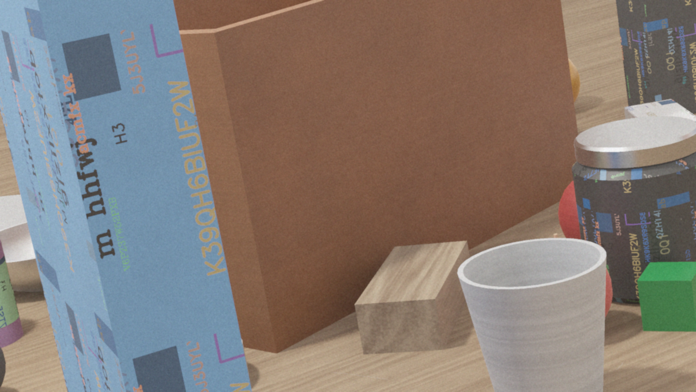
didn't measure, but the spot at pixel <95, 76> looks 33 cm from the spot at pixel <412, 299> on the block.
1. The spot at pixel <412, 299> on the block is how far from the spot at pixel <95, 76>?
36.8 cm
